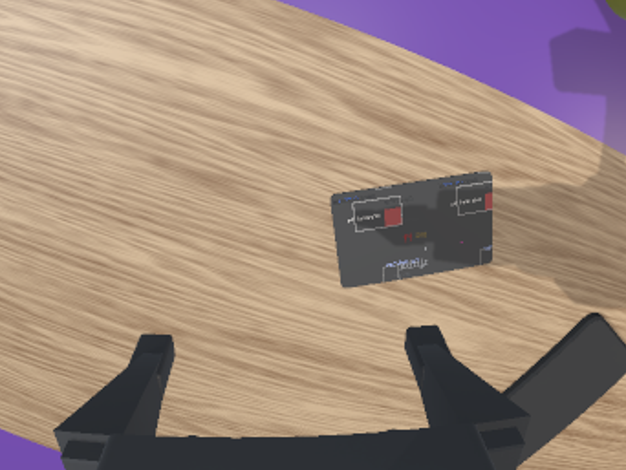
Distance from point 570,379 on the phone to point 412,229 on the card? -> About 16.2 centimetres
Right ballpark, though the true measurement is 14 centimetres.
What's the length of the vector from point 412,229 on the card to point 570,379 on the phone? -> 14 centimetres
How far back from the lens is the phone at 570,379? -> About 27.1 centimetres
